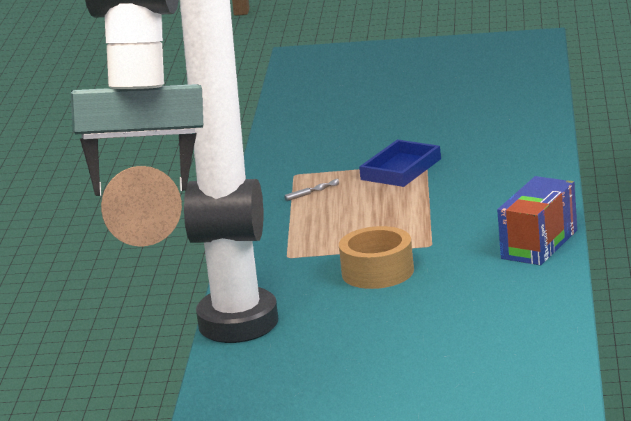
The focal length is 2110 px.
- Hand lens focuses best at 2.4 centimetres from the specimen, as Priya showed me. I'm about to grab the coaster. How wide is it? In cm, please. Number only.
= 9
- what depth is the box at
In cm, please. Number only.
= 291
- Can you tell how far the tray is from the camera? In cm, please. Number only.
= 332
